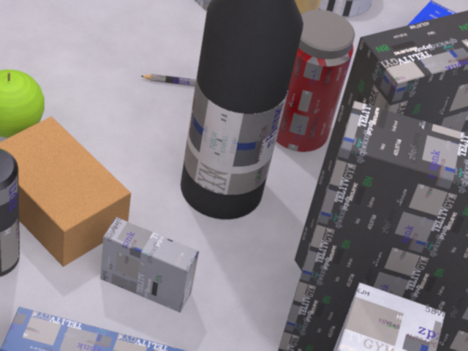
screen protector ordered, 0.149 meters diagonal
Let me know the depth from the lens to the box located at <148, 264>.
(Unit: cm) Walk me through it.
Physical size: about 9.1 cm
Opposite edges: (102, 245), (192, 283)
Size in the image = sqrt((192 - 102)^2 + (283 - 245)^2) = 98 px
Focal length: about 1080 px
Depth = focal length * physical size / size in the image = 1080 * 9.1 / 98 = 100.3 cm
